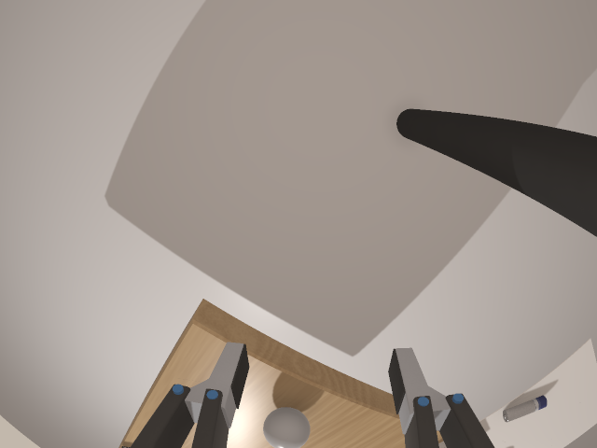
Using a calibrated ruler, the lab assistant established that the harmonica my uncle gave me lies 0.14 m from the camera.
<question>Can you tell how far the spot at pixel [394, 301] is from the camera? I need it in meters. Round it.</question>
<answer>1.06 m.</answer>
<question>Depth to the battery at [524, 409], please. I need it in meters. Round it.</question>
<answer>0.22 m.</answer>
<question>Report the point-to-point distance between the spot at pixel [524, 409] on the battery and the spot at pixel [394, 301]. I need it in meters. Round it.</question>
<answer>0.85 m.</answer>
